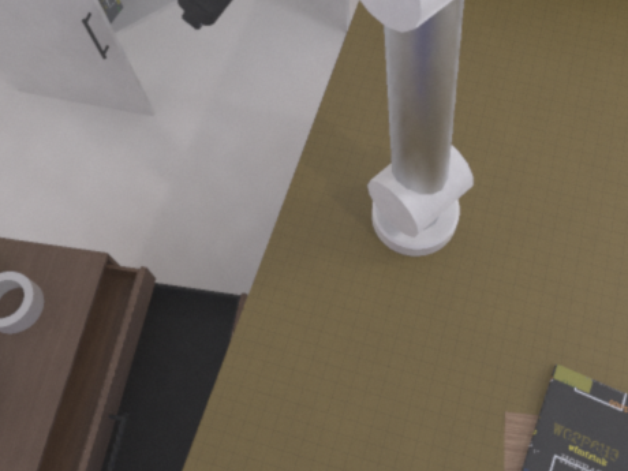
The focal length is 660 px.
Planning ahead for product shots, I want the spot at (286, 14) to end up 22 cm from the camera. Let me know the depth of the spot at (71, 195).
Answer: 192.3 cm
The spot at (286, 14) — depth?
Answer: 213 cm
